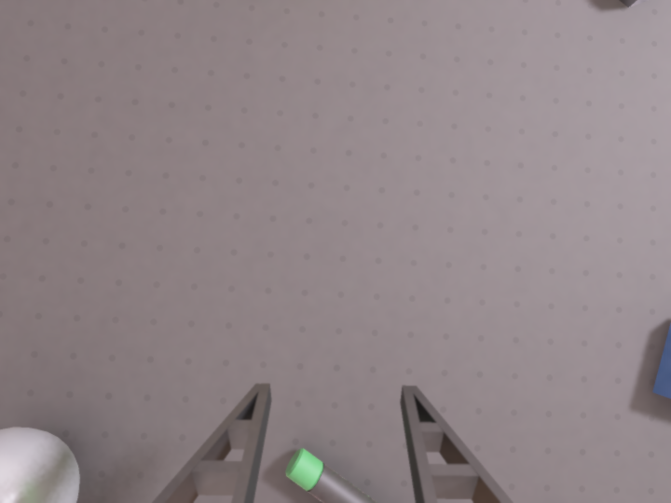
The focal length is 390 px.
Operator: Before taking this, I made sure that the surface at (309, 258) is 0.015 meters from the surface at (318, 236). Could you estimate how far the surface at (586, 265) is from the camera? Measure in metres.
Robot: 0.25
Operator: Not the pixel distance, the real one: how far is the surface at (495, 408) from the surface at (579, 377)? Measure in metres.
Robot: 0.058
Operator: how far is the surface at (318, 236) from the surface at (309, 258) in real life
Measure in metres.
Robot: 0.015
